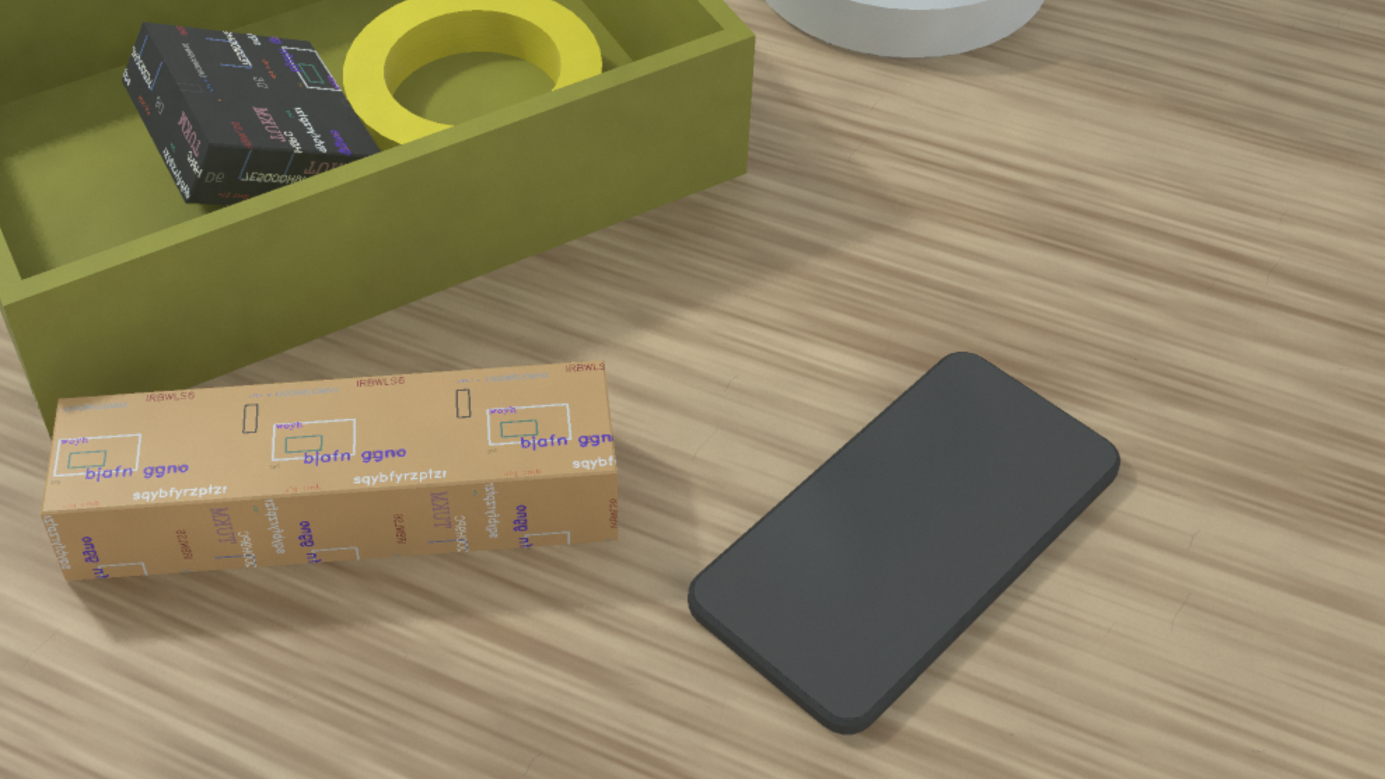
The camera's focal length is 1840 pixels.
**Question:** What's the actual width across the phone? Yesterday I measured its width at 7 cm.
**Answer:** 7 cm.

